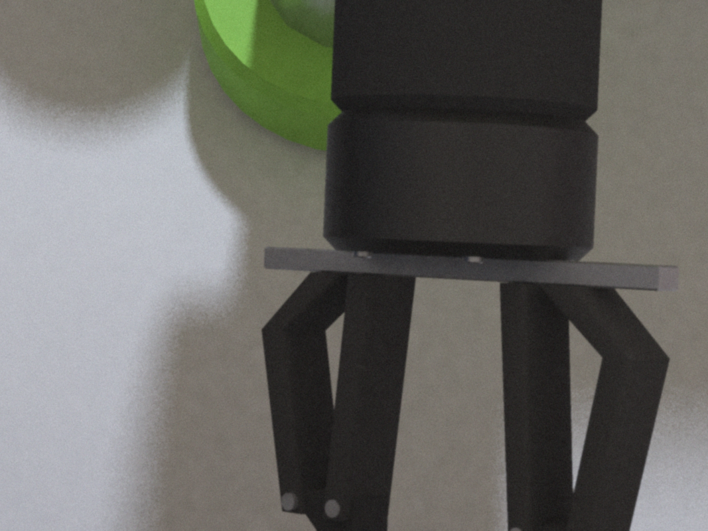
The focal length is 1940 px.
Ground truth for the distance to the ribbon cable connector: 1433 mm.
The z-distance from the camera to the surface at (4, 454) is 714 mm.
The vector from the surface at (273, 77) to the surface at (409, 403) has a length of 135 mm.
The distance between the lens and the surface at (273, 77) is 741 mm.
